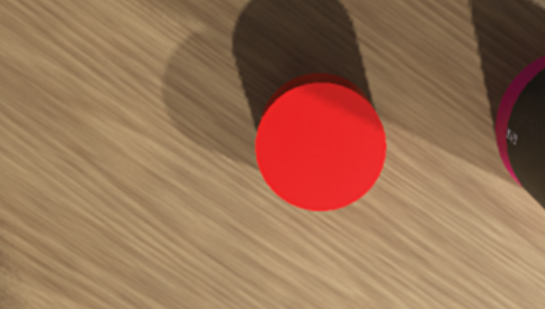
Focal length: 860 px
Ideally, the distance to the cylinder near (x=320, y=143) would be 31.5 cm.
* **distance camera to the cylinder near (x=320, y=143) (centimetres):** 25
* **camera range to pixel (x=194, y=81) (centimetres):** 27.2
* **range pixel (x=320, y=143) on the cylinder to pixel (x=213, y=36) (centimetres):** 5
